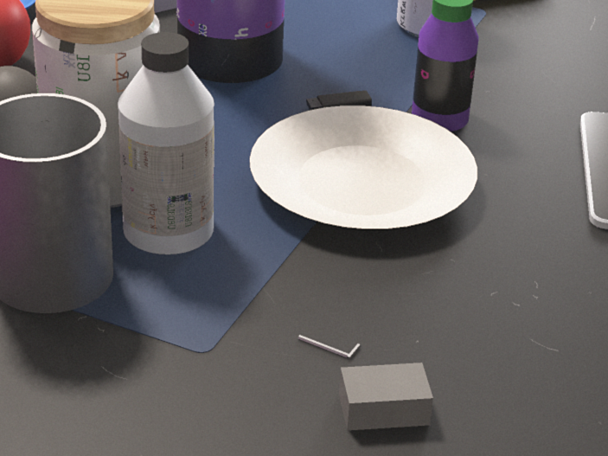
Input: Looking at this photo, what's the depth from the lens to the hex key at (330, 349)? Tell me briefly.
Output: About 34.5 inches from the camera.
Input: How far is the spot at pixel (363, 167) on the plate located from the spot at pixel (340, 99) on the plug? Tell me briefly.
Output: Roughly 3.6 inches.
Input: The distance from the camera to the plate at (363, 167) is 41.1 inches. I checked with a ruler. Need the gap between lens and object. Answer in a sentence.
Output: That's 41.1 inches.
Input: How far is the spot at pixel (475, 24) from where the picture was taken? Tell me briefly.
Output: 49.2 inches.
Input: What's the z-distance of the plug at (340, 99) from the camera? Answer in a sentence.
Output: The camera is 43.9 inches from the plug at (340, 99).
